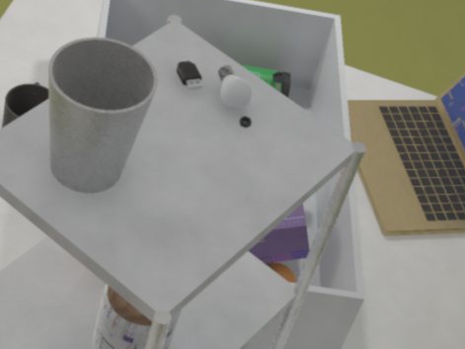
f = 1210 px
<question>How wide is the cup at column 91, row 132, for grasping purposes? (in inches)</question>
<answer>3 inches</answer>
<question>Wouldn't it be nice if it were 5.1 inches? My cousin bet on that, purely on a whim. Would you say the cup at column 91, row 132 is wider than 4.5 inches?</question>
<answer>nope</answer>
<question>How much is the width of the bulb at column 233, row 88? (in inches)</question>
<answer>1 inch</answer>
